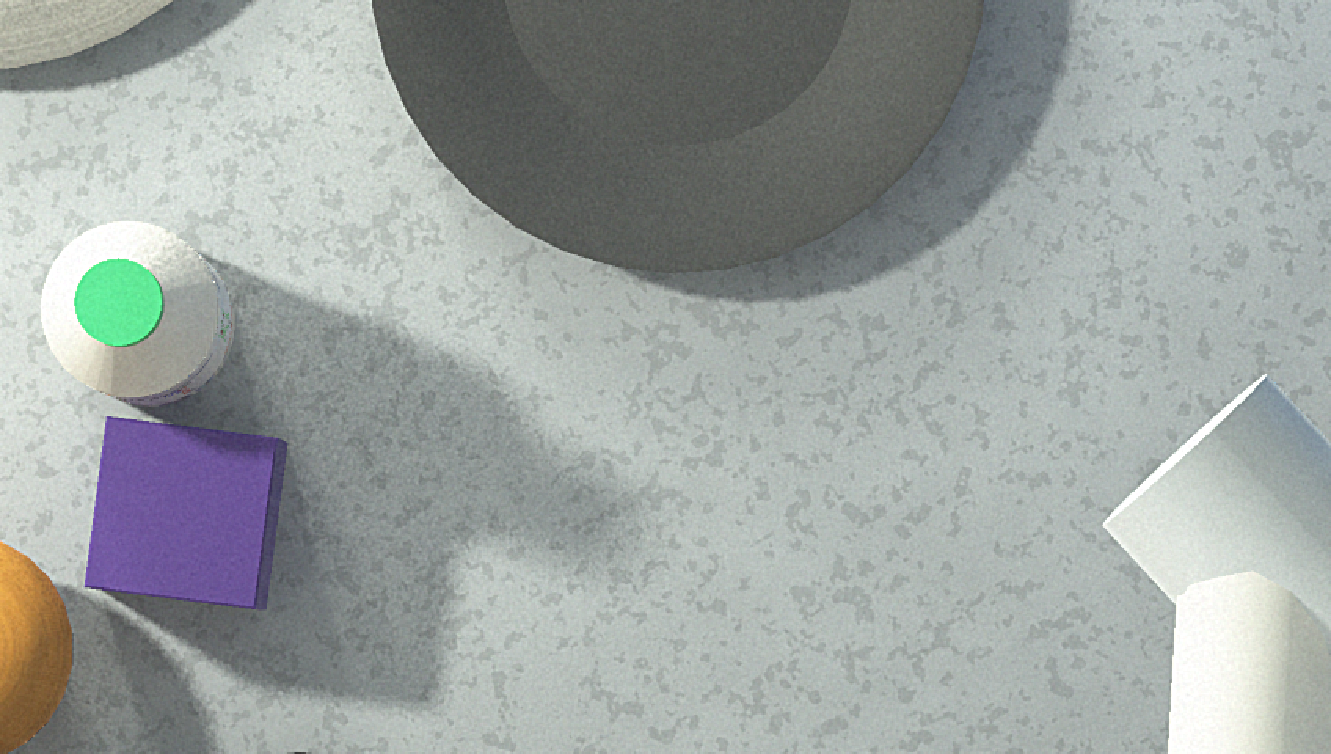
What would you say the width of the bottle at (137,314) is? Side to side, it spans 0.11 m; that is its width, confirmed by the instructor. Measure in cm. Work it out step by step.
True size ≈ 11.0 cm, as given
Answer: 11.0 cm
